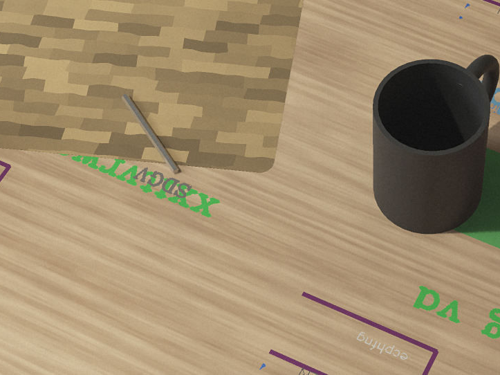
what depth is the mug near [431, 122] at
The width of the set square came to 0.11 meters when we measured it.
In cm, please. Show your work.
Real span ~ 6.6 cm
Edges: (373, 132), (485, 148)
Span in pixels = sqrt((485 - 373)**2 + (148 - 132)**2) = 113 px
Focal length ~ 1510 px
Depth = focal length * real span / span in pixels = 1510 * 6.6 / 113 = 88.2 cm
